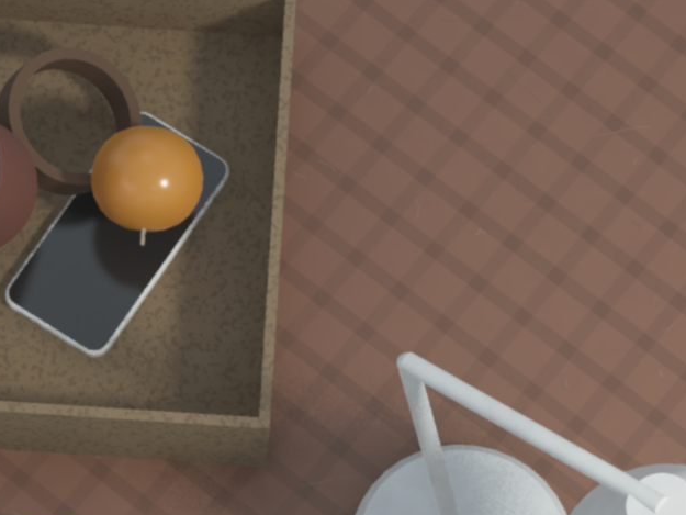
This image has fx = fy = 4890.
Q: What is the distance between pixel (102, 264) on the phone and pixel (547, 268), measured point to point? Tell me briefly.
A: About 0.28 metres apart.
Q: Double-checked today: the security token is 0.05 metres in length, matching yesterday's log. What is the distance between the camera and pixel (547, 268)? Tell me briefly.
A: Depth: 3.13 metres.
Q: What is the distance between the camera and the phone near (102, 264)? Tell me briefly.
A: 3.11 metres or so.
